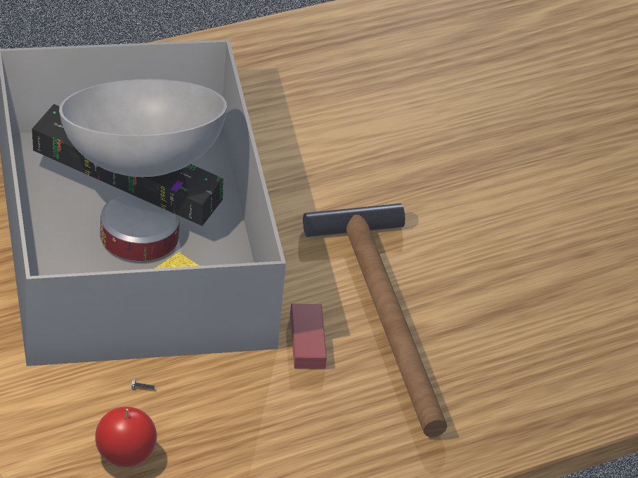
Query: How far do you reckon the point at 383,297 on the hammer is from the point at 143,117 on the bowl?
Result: 0.3 metres.
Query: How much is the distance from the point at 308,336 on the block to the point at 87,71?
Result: 0.4 metres.
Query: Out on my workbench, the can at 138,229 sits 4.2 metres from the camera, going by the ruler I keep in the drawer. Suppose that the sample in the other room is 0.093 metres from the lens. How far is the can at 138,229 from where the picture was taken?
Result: 4.2 metres.
